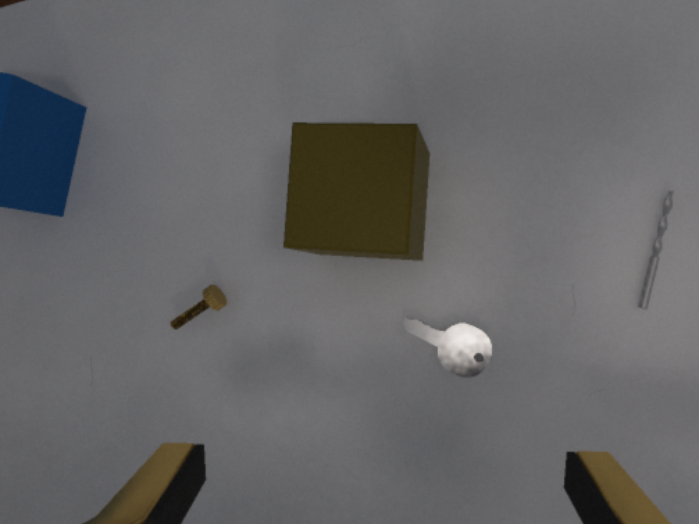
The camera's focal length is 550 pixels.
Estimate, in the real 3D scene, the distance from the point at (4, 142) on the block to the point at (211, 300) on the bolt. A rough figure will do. 11 centimeters
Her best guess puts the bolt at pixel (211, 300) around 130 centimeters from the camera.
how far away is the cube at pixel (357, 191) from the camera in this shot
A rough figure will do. 21 centimeters
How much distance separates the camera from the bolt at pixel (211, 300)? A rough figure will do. 26 centimeters
